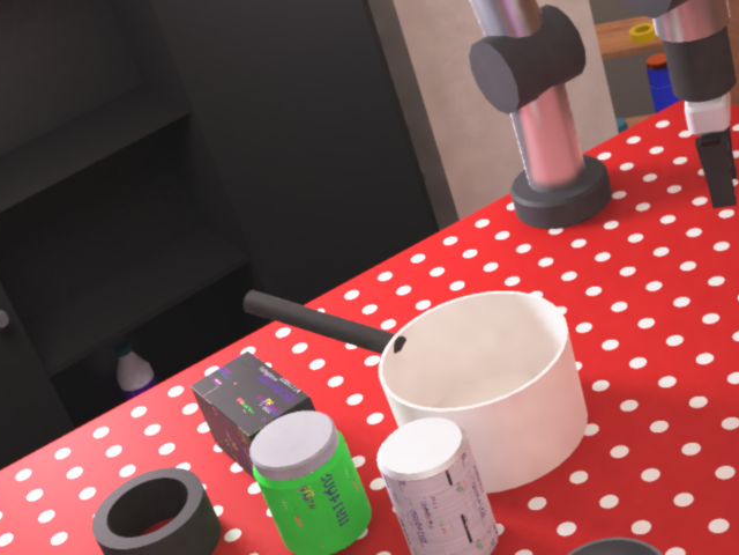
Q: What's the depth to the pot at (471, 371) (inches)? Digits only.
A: 52.8
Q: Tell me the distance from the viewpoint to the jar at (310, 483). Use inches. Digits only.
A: 45.7
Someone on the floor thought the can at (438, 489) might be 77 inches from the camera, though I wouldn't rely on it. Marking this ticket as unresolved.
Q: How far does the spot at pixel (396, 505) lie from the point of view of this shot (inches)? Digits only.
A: 44.1
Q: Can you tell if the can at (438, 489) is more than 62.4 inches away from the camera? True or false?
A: false
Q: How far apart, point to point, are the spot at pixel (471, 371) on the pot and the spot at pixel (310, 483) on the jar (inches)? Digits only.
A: 9.6
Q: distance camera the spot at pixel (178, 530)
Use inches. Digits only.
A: 48.1
